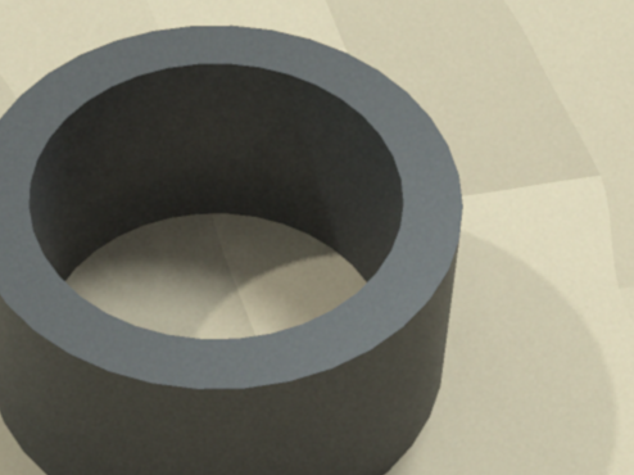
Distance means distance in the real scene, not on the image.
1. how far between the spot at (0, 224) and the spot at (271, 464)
Just about 7.2 centimetres.
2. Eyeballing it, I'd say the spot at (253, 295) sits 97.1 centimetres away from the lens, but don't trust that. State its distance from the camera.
48.9 centimetres from the camera.
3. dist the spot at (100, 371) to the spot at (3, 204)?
It comes to 4.7 centimetres.
